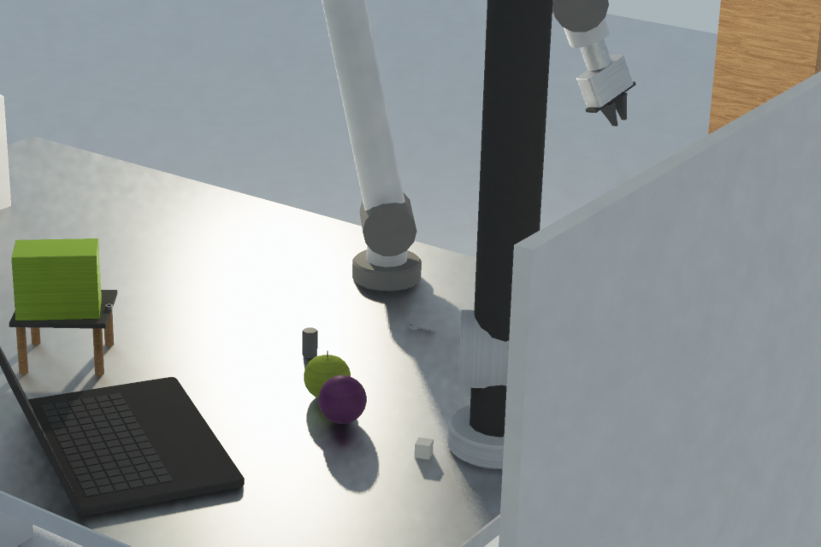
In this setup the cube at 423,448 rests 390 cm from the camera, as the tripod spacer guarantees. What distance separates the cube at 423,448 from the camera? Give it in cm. You said it's 390 cm.
